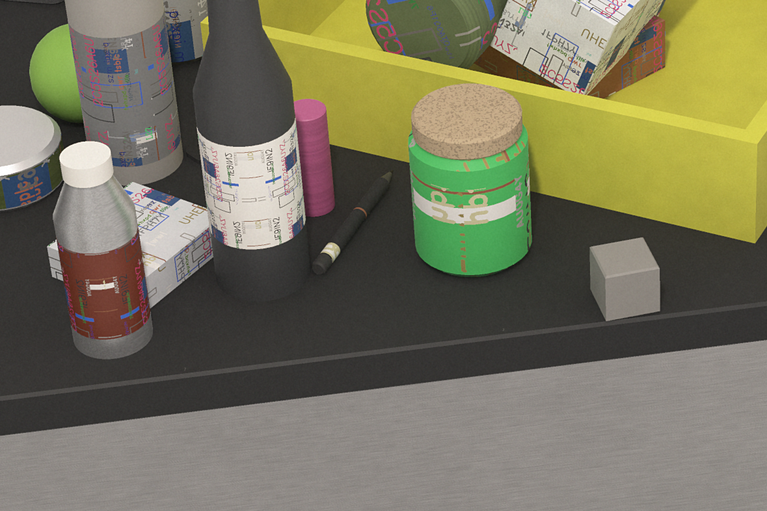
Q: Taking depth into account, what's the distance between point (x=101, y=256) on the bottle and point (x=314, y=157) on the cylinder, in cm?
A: 19 cm
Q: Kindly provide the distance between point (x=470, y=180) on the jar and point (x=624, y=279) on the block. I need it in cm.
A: 11 cm
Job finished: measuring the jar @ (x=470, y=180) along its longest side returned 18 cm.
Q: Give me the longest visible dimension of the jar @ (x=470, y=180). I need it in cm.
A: 18 cm
